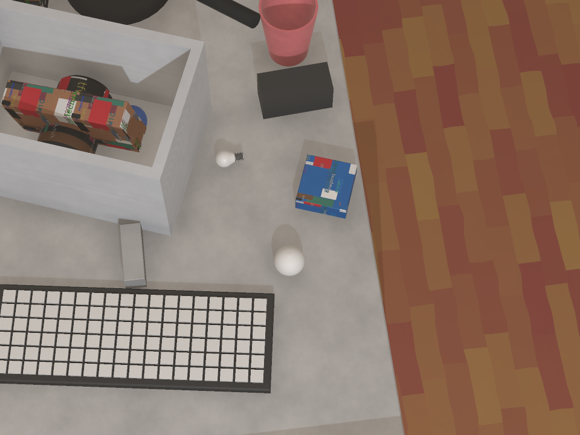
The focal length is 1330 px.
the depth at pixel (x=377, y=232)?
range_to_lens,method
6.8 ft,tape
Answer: 6.8 ft
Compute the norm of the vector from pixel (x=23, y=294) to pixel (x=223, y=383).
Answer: 0.8 ft
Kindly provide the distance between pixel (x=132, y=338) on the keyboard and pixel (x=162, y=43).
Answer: 1 ft
